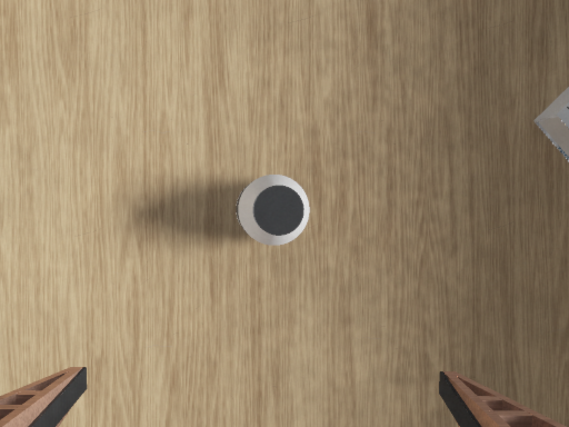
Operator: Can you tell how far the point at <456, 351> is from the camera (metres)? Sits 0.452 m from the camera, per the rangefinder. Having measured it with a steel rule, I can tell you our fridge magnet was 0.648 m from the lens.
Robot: 0.452 m
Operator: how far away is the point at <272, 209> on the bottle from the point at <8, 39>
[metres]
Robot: Around 0.245 m
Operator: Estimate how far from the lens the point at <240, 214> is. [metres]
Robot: Around 0.358 m
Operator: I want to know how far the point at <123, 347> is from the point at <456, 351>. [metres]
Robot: Around 0.262 m
